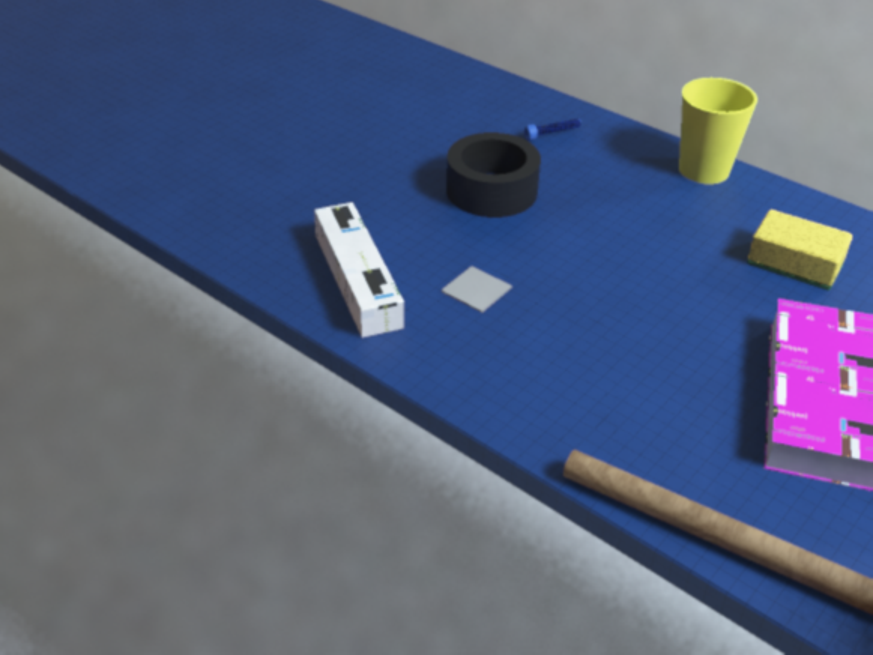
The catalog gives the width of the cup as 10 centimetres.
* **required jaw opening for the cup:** 10 centimetres.
